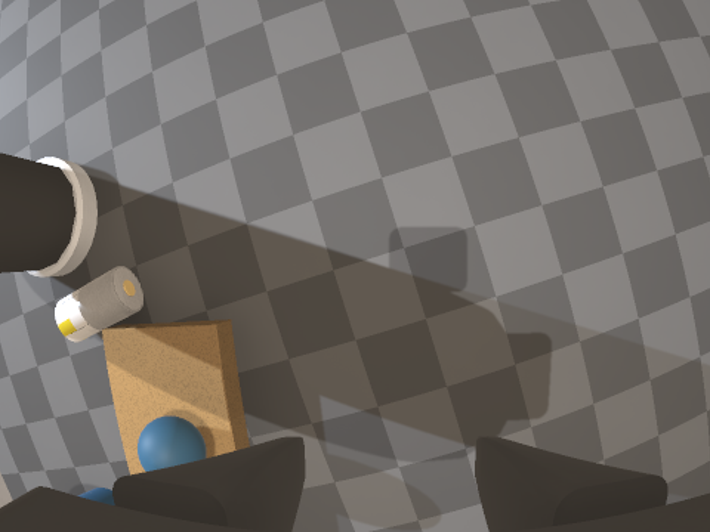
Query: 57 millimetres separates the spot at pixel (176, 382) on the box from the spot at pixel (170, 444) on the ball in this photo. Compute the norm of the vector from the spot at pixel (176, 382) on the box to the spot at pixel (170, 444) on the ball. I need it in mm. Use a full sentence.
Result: Between the spot at pixel (176, 382) on the box and the spot at pixel (170, 444) on the ball, the distance is 57 millimeters.
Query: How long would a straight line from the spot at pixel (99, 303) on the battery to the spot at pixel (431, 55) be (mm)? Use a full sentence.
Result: A straight line from the spot at pixel (99, 303) on the battery to the spot at pixel (431, 55) would be 324 millimeters long.
